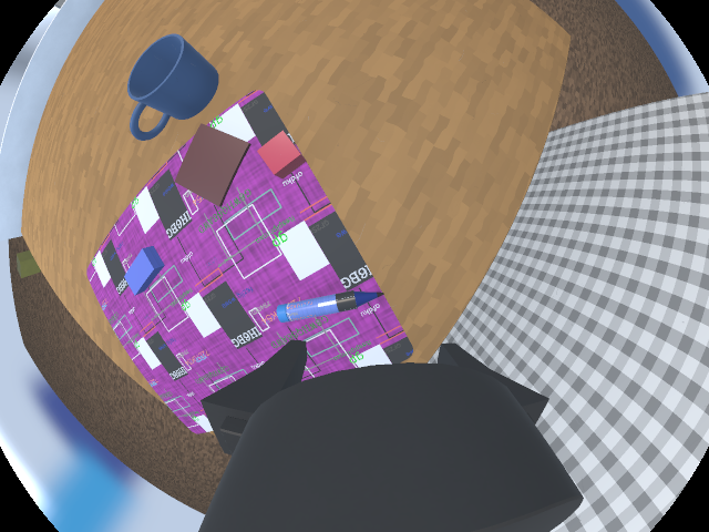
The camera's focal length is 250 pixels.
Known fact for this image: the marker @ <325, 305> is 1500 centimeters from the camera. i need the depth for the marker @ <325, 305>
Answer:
It looks closer to 23 centimeters, so I'd double-check that 1500 centimeters.
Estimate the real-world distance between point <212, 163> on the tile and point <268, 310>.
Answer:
about 17 centimeters
